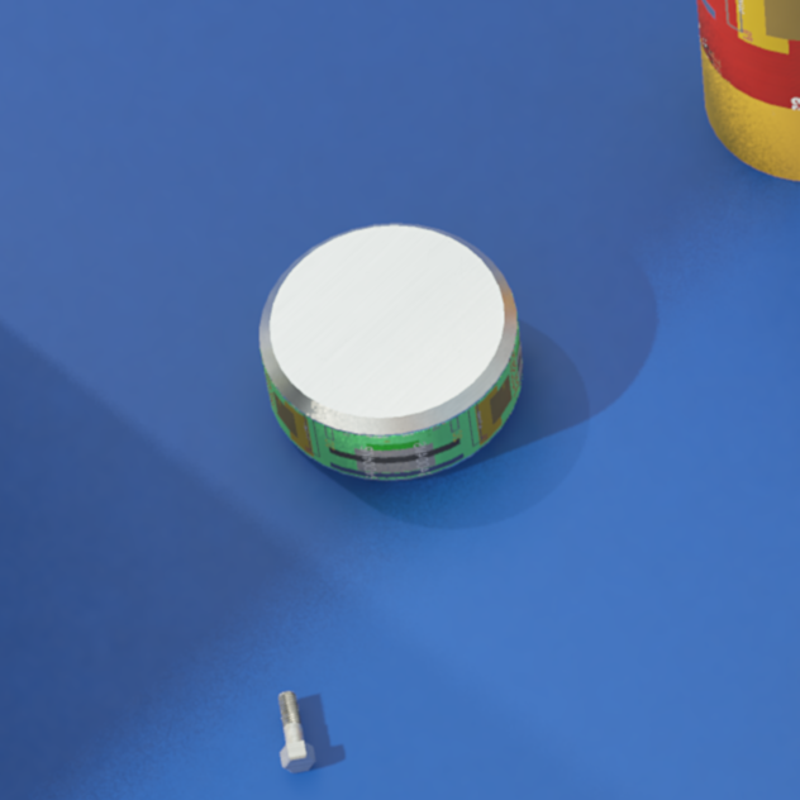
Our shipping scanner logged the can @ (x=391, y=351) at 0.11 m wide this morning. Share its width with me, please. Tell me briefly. Measured across, the can @ (x=391, y=351) comes to 0.11 m.
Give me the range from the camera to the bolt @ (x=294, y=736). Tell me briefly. The camera is separated from the bolt @ (x=294, y=736) by 2.43 m.
